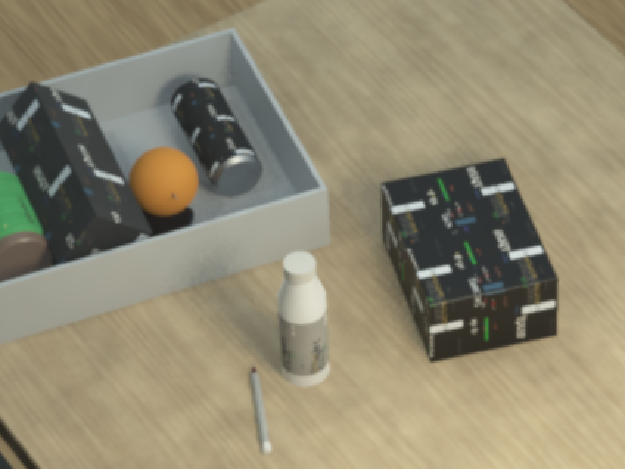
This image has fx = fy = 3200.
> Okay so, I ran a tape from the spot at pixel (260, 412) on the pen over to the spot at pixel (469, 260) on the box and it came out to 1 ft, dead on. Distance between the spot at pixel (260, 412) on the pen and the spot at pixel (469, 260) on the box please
1 ft.
